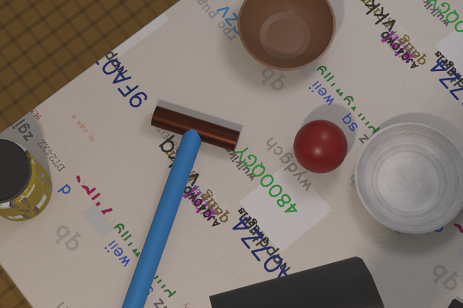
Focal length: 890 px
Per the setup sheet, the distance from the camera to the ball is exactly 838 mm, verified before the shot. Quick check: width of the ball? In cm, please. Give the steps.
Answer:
Distance from the camera ≈ 83.8 cm (given)
Edges: (293, 146), (347, 146)
Span in the image = 347 - 293 = 54 px
Real span = distance from the camera × span in the image / focal length = 83.8 × 54 / 890 = 5.1 cm
